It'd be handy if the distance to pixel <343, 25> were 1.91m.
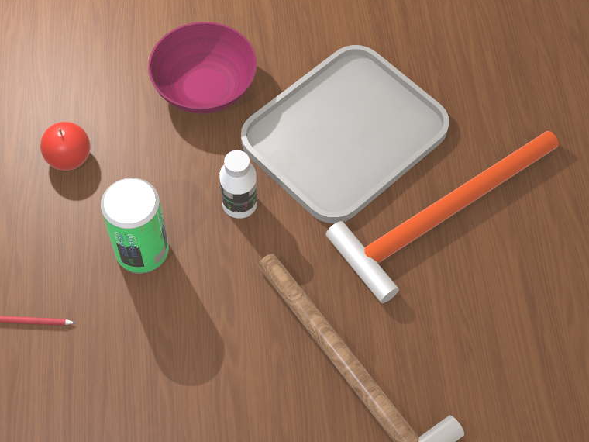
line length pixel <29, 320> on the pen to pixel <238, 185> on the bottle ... 0.29m
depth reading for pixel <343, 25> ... 1.43m
